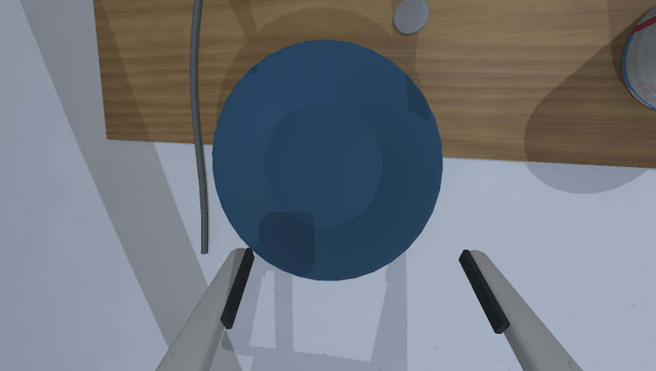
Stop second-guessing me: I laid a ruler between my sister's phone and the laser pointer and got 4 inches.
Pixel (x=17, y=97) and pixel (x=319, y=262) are 16.1 inches apart.
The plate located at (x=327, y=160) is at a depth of 7.1 inches.
